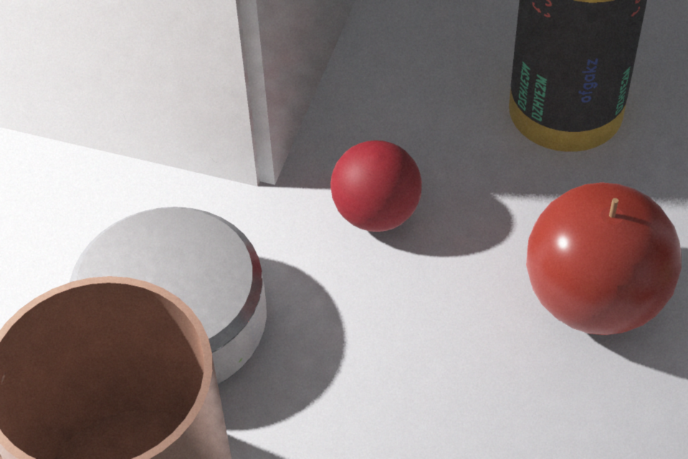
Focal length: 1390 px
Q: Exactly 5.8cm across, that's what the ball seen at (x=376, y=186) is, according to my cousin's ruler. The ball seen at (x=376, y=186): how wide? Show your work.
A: Actual span: about 5.8 cm (as stated)
So the width is 5.8 cm.
